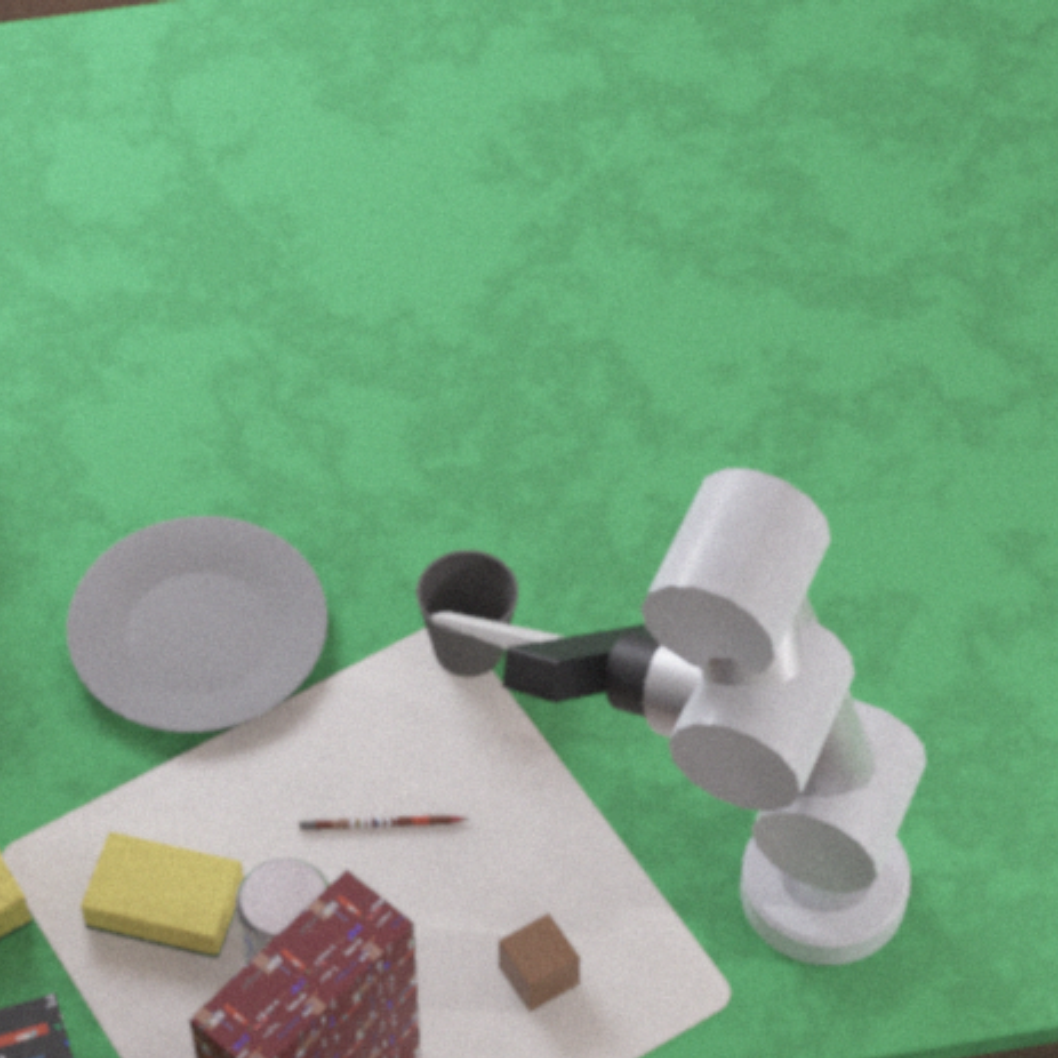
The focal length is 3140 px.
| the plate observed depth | 2.42 m. |
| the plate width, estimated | 0.2 m. |
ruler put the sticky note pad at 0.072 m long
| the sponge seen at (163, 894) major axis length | 0.11 m. |
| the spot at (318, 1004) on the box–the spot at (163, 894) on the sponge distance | 0.27 m. |
